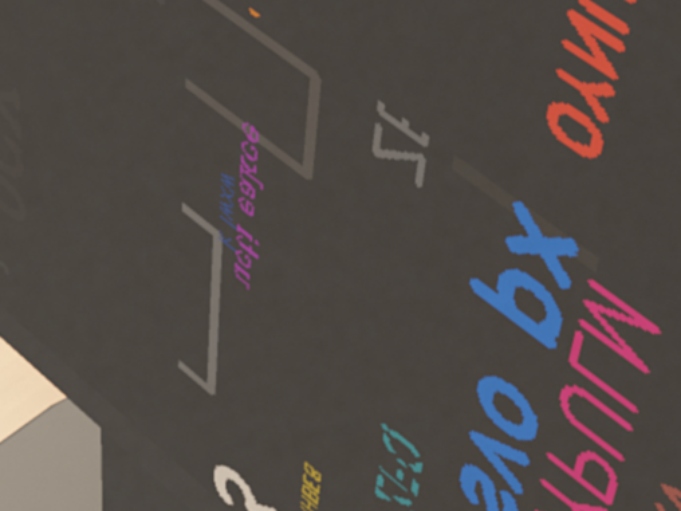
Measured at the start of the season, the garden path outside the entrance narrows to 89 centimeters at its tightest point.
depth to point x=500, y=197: 26.3 centimeters.
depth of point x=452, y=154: 26.6 centimeters.
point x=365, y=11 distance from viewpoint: 26.3 centimeters.
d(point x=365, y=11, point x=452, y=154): 2.1 centimeters.
